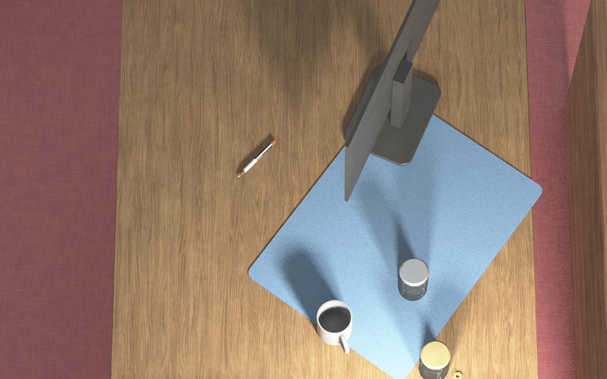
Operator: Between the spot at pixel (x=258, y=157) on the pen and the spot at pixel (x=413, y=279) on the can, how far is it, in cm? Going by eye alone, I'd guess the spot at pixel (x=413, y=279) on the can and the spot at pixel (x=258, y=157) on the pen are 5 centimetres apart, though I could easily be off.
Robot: Looks like 50 centimetres.
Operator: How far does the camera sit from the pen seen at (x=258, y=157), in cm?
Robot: The camera is 534 centimetres from the pen seen at (x=258, y=157).
